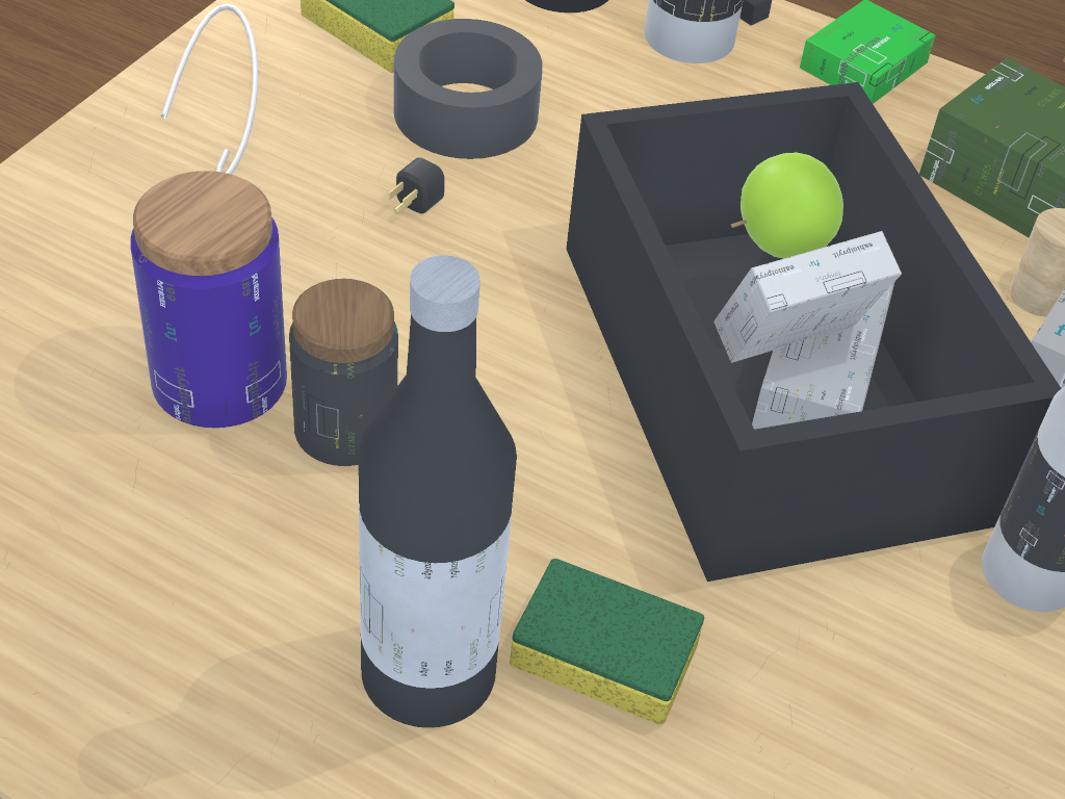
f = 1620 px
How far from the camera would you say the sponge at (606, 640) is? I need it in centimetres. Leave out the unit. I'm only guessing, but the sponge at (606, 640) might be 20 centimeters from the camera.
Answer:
89.9
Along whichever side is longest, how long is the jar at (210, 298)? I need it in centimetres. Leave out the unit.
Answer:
16
